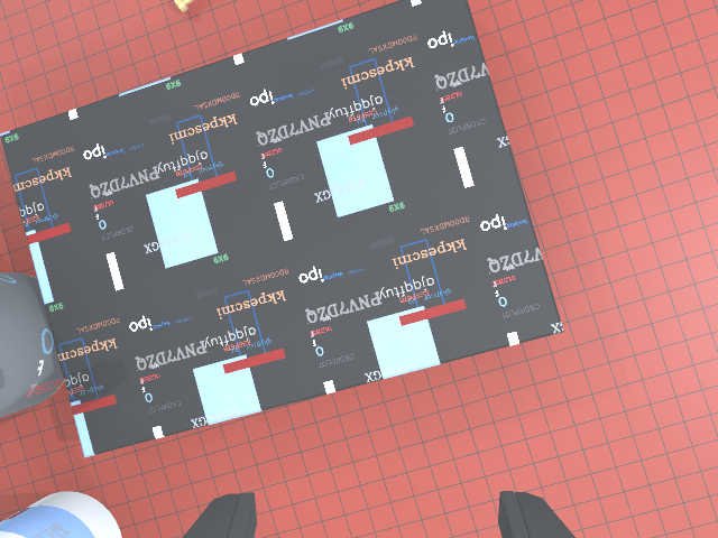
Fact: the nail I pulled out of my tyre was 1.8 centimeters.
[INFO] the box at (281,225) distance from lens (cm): 21
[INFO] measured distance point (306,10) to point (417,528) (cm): 19
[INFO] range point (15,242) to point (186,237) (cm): 8
